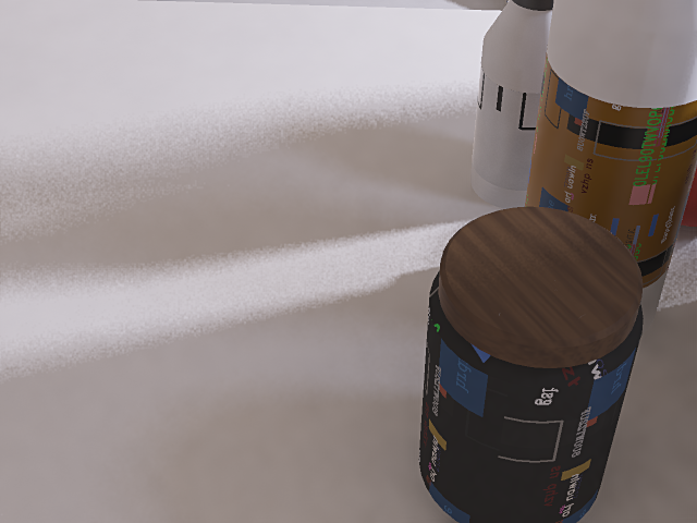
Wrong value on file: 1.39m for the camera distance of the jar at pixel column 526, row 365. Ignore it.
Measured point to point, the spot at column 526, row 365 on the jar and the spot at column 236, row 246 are 0.26m apart.
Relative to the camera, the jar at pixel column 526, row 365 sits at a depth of 0.39m.
